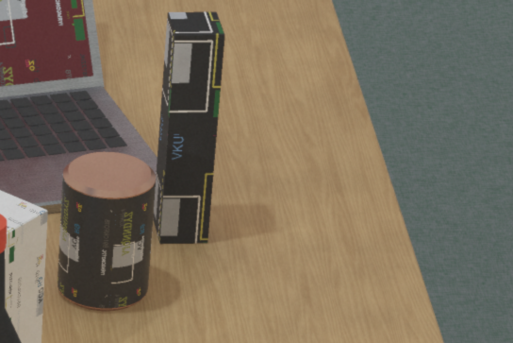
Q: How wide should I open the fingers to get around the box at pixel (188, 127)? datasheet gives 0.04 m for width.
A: For the box at pixel (188, 127), the width is 0.04 m.
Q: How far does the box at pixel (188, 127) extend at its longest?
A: The true length of the box at pixel (188, 127), not its pixel size, is 0.17 m.
